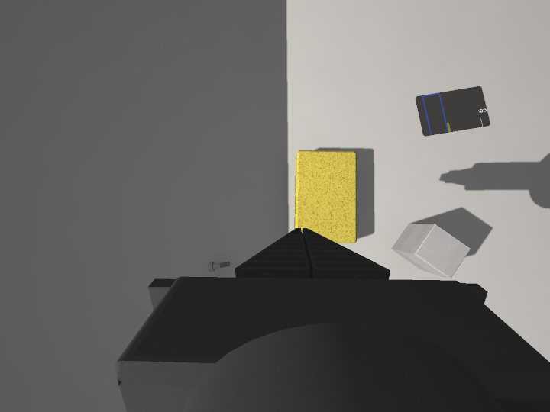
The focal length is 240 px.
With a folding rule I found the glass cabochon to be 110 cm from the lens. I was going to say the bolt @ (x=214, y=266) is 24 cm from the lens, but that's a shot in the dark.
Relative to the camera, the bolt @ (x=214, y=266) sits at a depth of 29.3 cm.
